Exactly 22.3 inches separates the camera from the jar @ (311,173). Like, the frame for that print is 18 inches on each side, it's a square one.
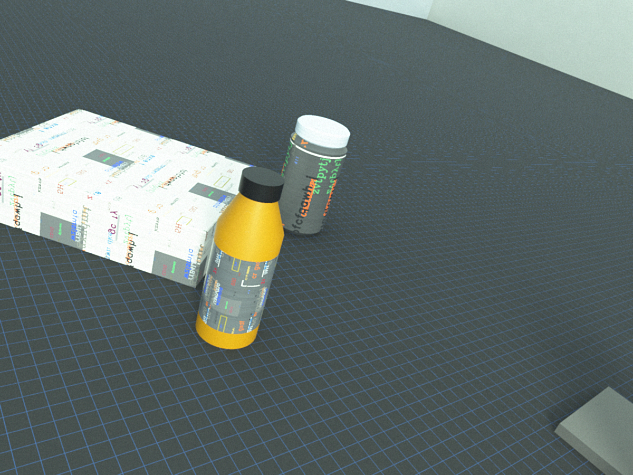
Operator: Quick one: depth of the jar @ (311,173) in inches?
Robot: 22.3 inches
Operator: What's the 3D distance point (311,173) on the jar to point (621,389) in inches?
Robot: Approximately 14.2 inches
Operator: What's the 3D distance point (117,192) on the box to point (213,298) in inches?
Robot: Approximately 5.5 inches
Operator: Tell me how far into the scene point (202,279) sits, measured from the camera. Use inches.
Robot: Approximately 19.2 inches
